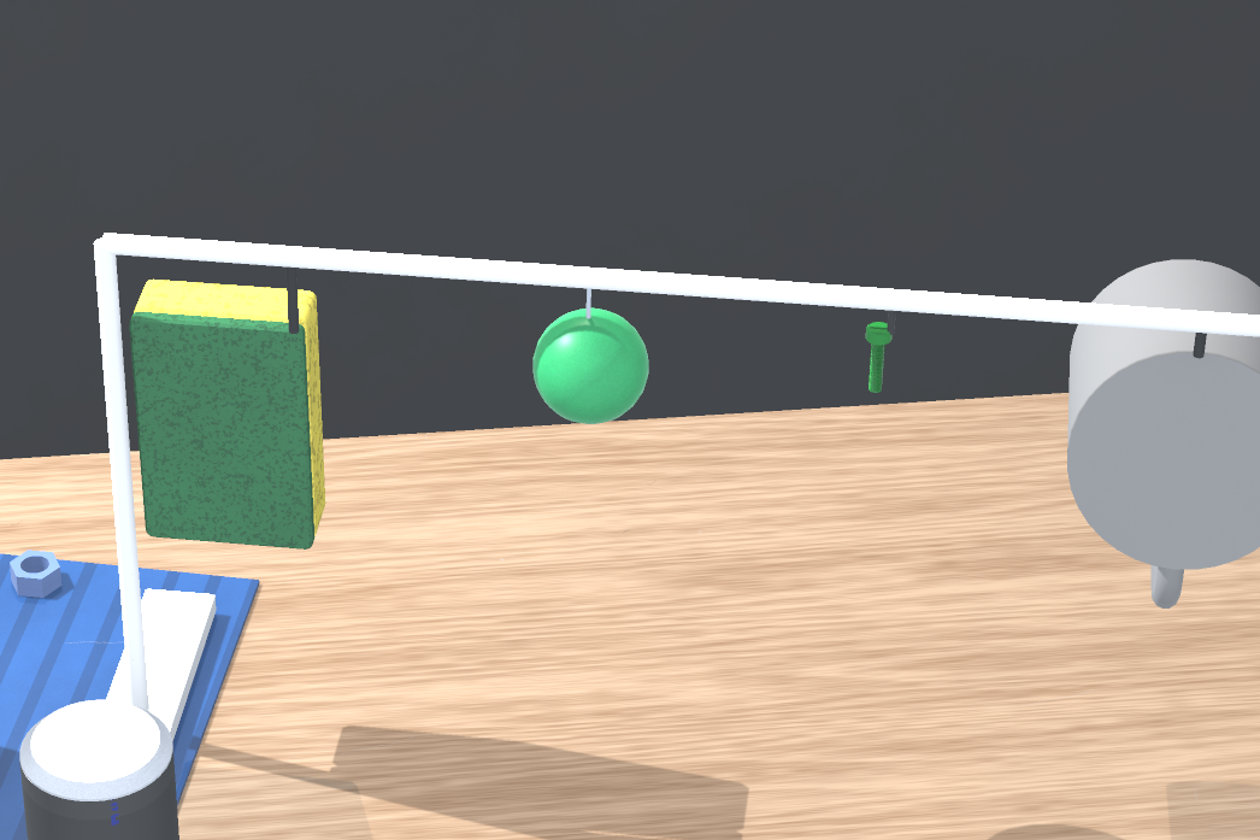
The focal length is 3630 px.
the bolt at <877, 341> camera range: 4.3 feet.
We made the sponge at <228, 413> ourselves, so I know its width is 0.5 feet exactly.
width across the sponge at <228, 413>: 0.5 feet.
